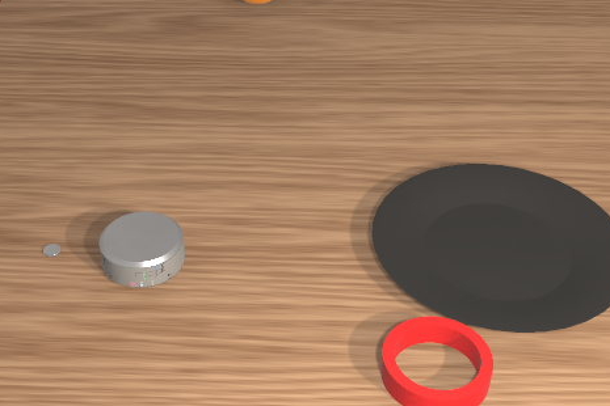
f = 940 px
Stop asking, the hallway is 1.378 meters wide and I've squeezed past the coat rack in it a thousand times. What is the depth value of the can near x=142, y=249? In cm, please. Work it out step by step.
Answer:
Actual size ≈ 8.3 cm
Endpoints: (100, 250), (184, 250)
Apparent size = 184 − 100 = 84 px
Distance from the camera = focal length × actual size ÷ apparent size = 940 × 8.3 ÷ 84 = 92.9 cm
